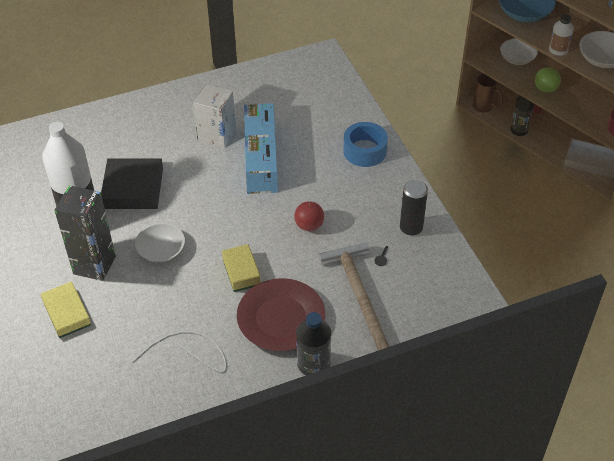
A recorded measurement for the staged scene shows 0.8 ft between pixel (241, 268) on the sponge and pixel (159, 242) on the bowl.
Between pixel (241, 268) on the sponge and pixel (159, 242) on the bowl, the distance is 0.8 ft.
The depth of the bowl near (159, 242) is 8.5 ft.
